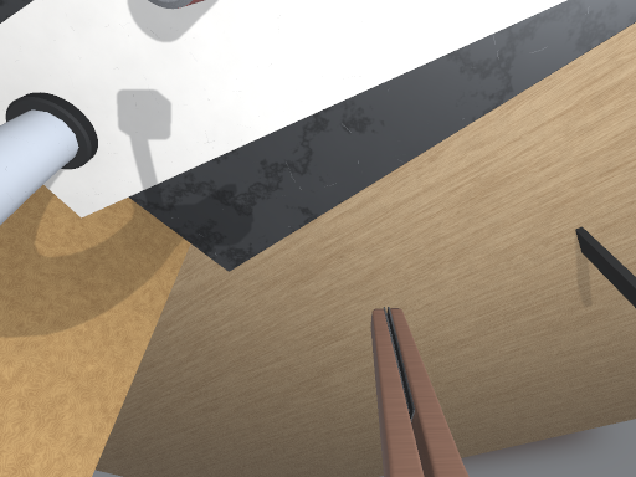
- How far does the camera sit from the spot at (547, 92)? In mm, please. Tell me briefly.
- Maybe 1115 millimeters.
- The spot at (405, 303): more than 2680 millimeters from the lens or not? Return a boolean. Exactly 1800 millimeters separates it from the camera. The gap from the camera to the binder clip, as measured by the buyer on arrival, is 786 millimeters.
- False
